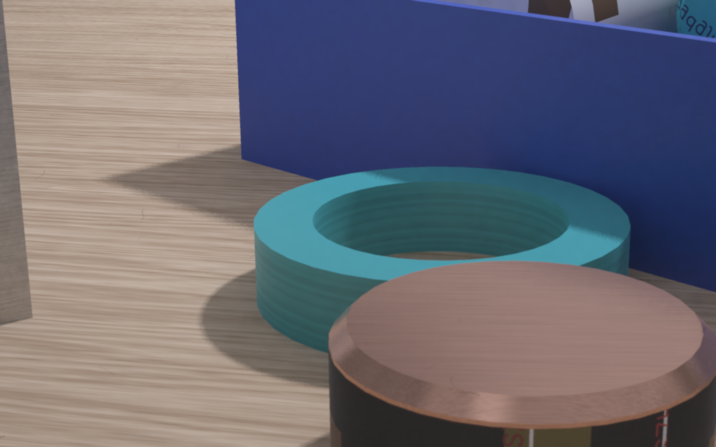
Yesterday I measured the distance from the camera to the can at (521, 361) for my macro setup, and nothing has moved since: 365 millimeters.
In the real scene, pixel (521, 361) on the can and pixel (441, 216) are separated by 224 millimeters, point to point.
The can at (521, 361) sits 365 millimeters from the camera.
